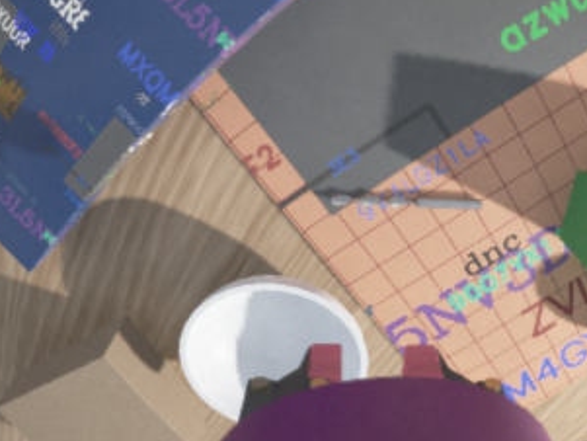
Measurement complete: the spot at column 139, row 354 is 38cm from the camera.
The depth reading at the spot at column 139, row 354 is 38cm.
